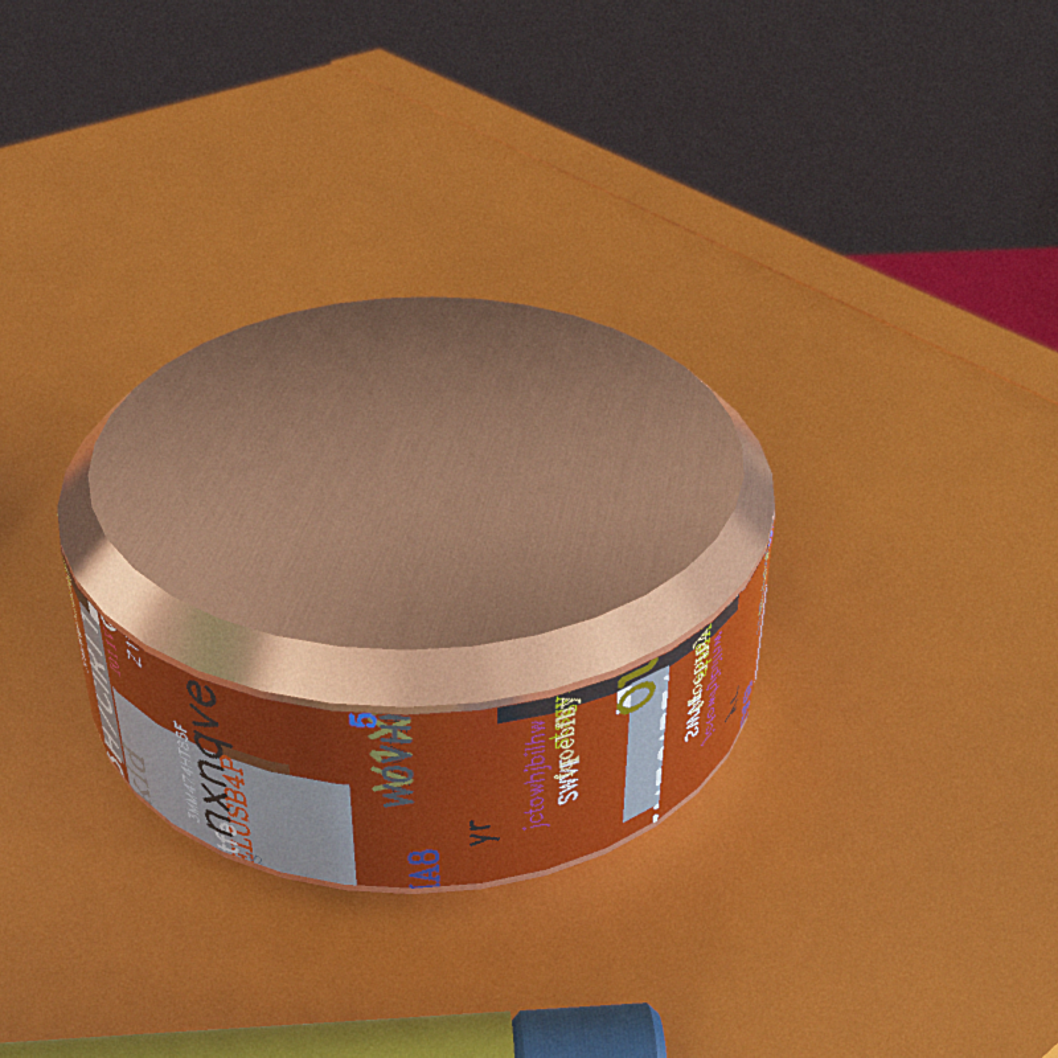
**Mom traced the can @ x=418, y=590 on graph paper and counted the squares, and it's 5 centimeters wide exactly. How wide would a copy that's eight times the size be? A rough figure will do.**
It works out to 40 centimeters.

